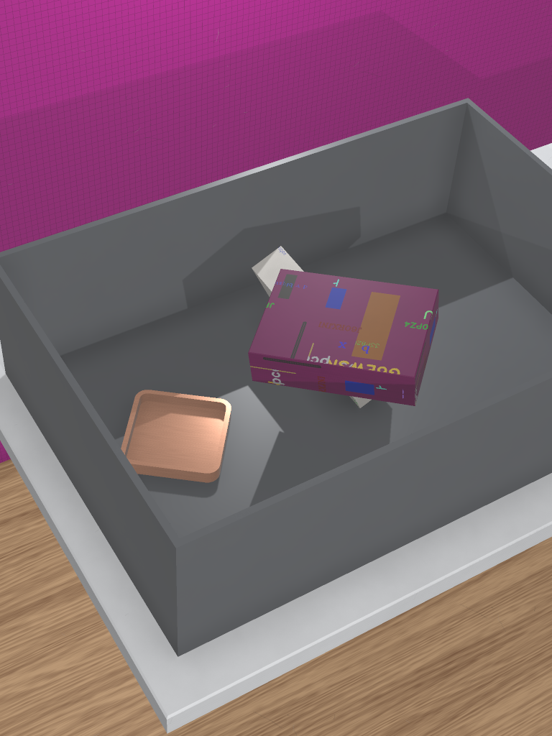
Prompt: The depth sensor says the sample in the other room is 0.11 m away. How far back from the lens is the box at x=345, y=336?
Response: Looks like 1.209 m.

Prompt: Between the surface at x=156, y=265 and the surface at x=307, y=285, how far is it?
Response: Estimated: 0.19 m.

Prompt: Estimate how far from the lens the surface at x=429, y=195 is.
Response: 1.529 m or so.

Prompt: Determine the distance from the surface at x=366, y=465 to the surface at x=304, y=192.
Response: They're about 0.437 m apart.

